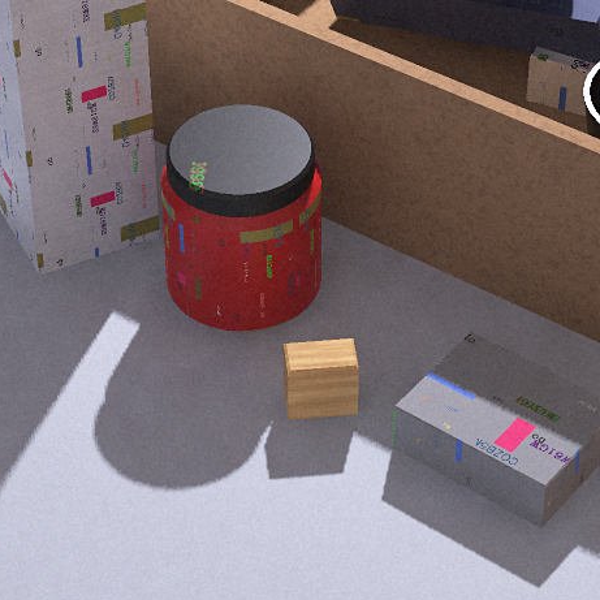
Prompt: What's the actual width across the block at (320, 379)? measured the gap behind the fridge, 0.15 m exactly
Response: 0.037 m wide.

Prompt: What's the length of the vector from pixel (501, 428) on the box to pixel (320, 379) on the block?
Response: Around 0.093 m.

